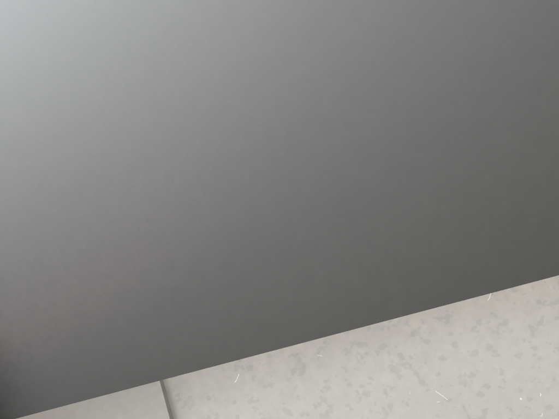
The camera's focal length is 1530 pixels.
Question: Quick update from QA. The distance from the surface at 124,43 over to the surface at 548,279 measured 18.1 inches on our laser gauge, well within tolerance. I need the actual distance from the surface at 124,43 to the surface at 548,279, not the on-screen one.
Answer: 18.1 inches.

